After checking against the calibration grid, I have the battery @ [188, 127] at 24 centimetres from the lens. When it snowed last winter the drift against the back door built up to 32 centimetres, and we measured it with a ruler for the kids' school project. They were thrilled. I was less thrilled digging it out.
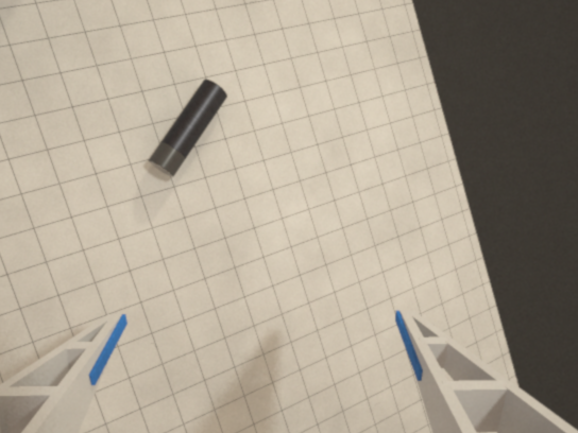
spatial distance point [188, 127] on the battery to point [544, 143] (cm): 142
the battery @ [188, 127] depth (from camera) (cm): 24
